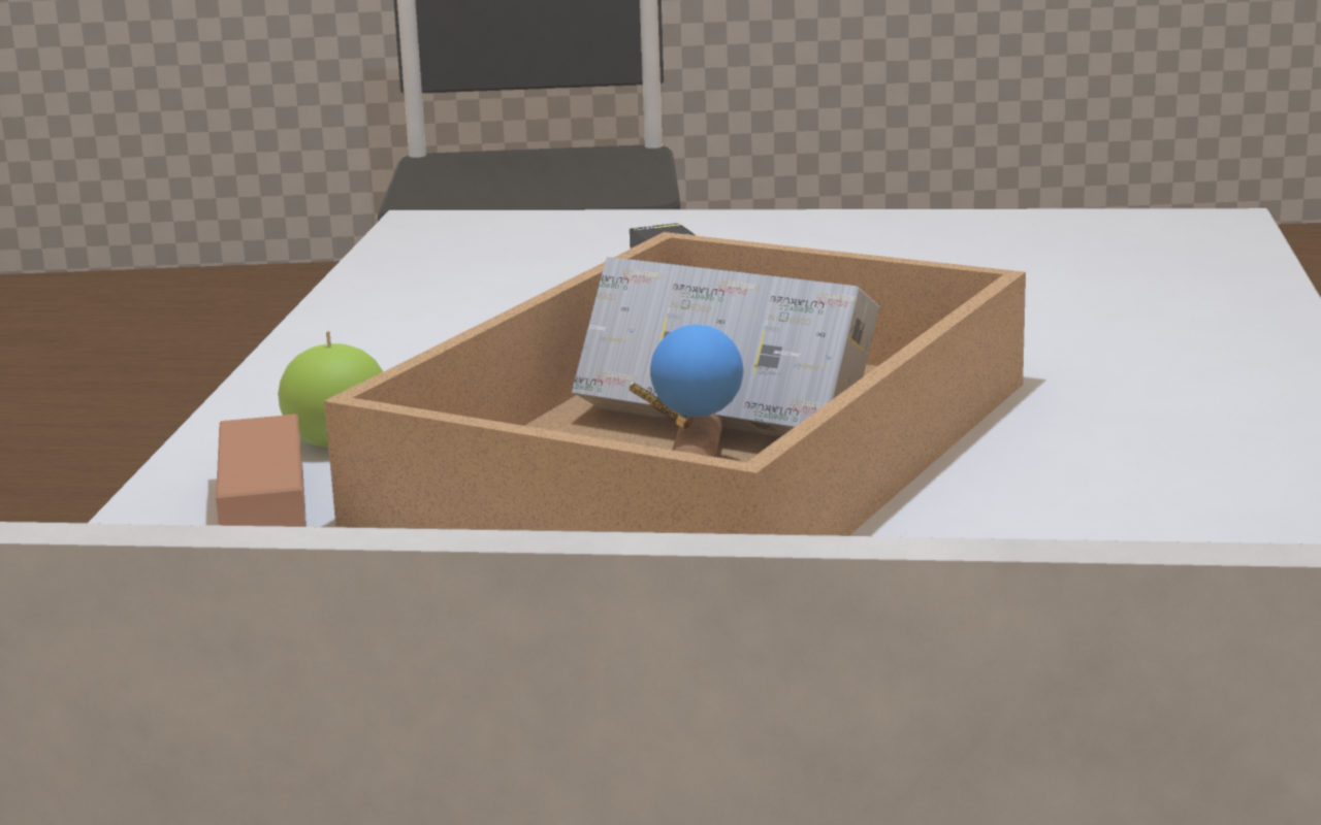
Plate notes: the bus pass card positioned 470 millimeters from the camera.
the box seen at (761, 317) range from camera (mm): 1253
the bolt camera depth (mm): 1222
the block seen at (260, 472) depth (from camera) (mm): 1148
